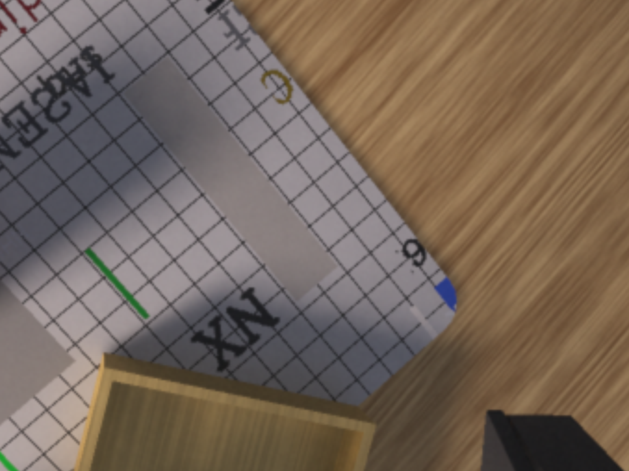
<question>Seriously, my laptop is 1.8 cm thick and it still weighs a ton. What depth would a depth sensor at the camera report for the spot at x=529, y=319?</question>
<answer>30.7 cm</answer>
